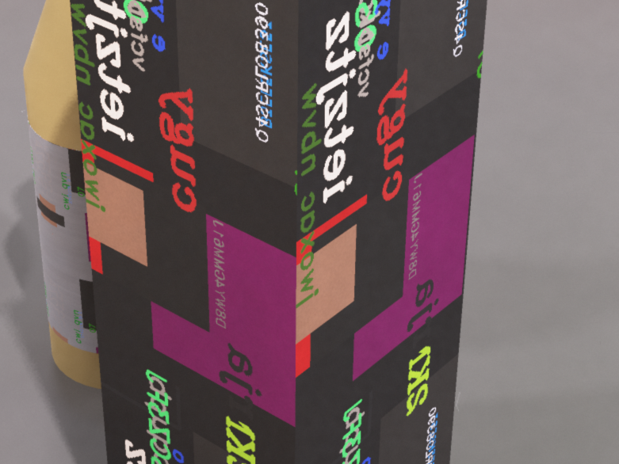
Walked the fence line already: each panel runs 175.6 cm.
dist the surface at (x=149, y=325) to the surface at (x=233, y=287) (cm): 3.9
